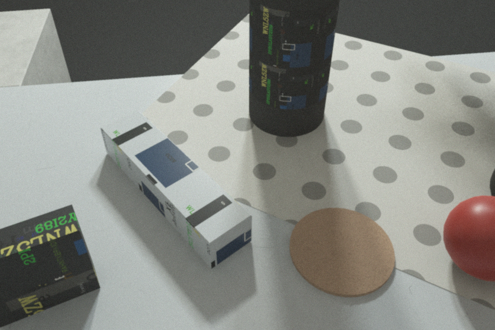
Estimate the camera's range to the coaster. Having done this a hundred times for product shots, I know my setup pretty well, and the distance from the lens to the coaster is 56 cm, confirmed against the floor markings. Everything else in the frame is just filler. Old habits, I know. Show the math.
Distance from the camera: about 56.0 cm, as given
Answer: 56.0 cm
